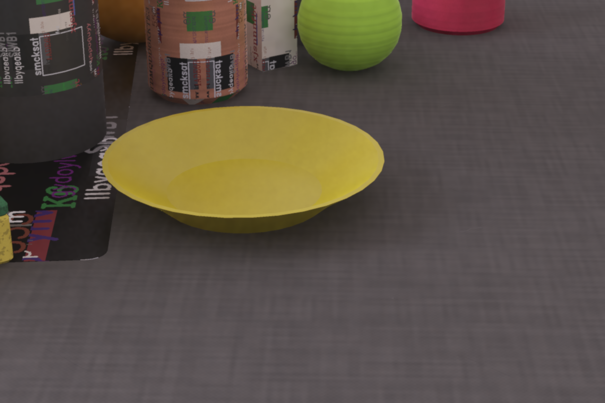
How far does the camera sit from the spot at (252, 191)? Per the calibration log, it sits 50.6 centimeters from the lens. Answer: The stated value is 50.6 centimeters.
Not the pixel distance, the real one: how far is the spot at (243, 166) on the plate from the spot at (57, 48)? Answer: Straight line: 9 centimeters.
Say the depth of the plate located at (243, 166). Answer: 52.9 centimeters.
